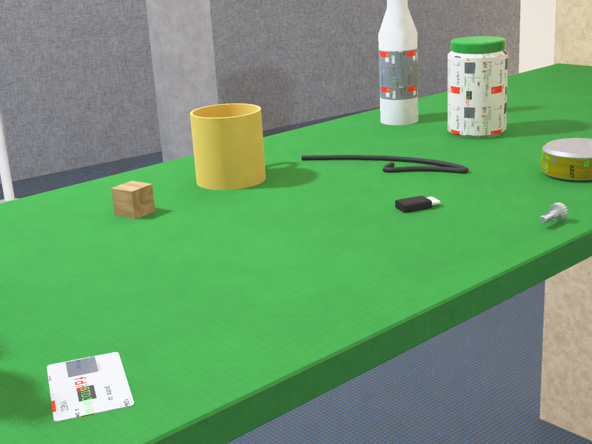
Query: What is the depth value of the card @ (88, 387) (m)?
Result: Approx. 0.625 m
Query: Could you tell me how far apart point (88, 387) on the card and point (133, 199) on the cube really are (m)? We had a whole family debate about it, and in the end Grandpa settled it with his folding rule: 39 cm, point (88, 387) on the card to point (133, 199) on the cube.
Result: 0.39 m
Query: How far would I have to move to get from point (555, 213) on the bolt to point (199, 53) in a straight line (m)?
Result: Approx. 3.319 m
